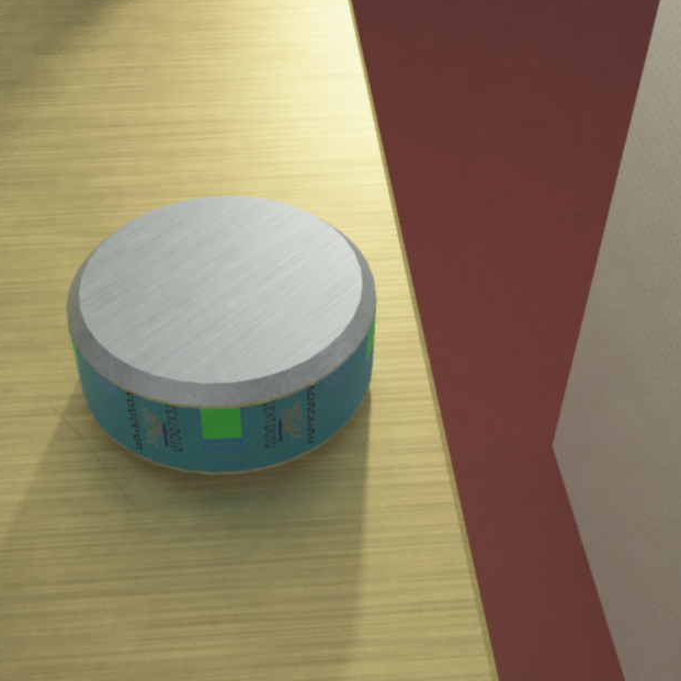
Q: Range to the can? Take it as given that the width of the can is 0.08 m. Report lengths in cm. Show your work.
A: True size: about 8.0 cm, as given
Endpoints: (70, 335), (374, 335)
Size in the image = 374 - 70 = 304 px
Focal length: about 1050 px
Distance from the camera = focal length * true size / size in the image = 1050 * 8.0 / 304 = 27.6 cm
